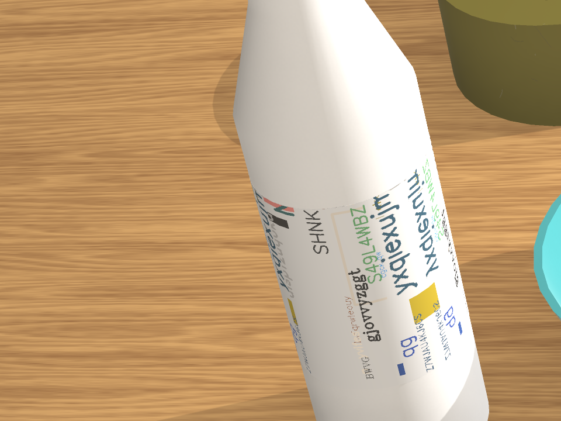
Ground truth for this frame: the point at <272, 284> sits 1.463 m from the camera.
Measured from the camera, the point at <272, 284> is 1.463 m away.
